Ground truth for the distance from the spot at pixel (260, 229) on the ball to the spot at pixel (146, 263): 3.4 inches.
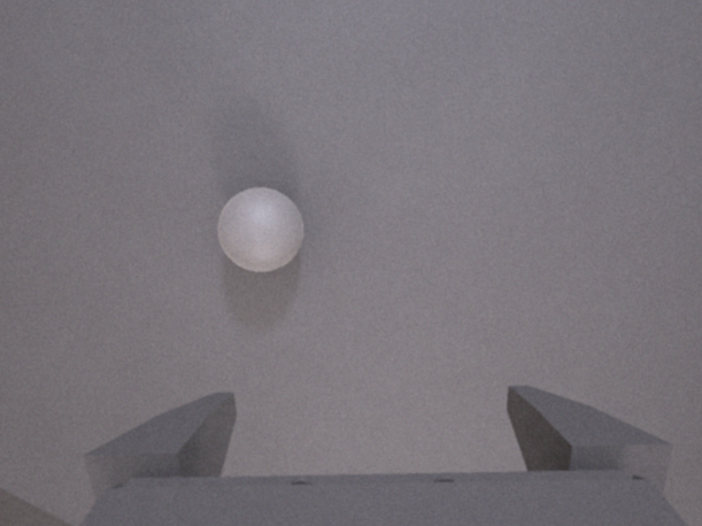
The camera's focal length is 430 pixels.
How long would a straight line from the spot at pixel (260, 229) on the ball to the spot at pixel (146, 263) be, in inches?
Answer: 3.4 inches.
